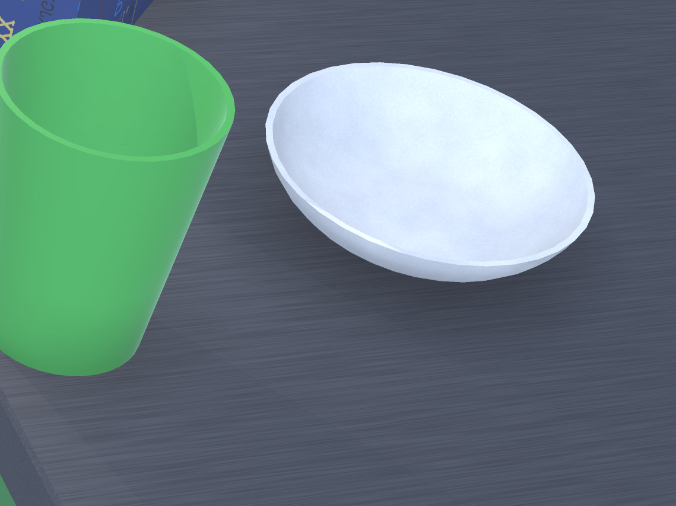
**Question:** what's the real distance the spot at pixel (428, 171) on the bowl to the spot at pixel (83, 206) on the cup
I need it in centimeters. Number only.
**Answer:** 26

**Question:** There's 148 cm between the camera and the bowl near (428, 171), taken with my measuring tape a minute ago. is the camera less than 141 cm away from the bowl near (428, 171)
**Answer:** No

